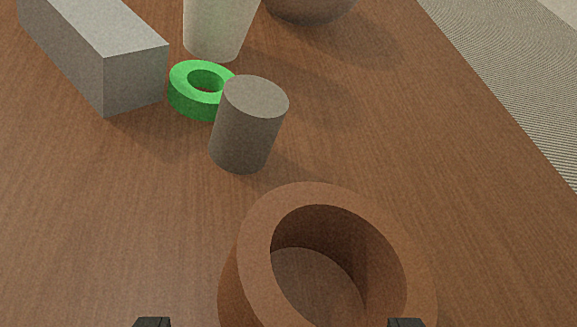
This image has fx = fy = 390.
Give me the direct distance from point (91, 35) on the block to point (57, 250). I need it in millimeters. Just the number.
144

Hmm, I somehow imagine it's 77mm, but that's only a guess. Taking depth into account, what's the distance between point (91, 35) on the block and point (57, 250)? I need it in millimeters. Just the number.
144

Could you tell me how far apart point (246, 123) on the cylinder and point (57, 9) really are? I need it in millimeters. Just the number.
160

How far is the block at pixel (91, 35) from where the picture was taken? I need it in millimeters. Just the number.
260

